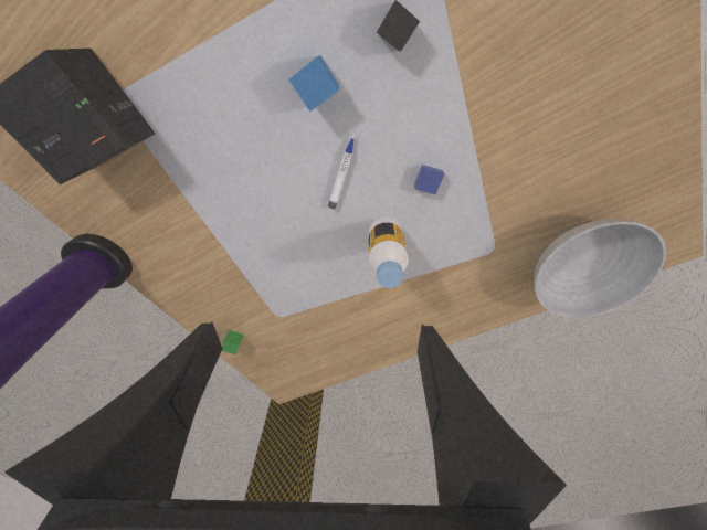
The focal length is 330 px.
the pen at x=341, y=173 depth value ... 40.2 cm
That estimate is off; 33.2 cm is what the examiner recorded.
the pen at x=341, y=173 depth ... 33.2 cm
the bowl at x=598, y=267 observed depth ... 39.4 cm
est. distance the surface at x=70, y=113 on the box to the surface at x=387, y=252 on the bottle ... 29.2 cm
